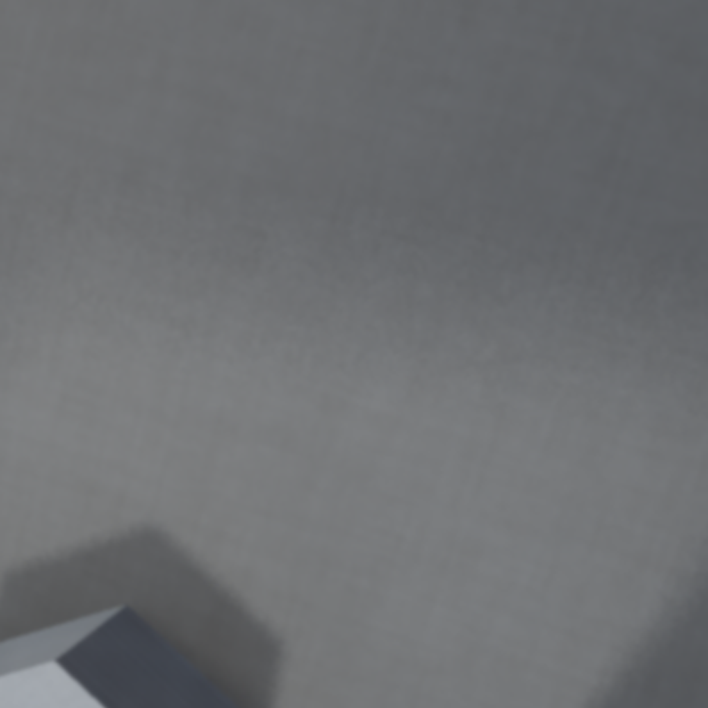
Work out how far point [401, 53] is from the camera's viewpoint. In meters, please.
The camera depth at point [401, 53] is 0.092 m.
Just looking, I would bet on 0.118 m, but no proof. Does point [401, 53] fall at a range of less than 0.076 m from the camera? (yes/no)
no
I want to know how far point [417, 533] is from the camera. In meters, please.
In camera coordinates, point [417, 533] has a depth of 0.093 m.
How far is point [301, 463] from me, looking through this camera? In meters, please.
Relative to the camera, point [301, 463] sits at a depth of 0.095 m.
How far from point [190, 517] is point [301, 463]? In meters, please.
The straight-line distance between point [301, 463] and point [190, 517] is 0.014 m.
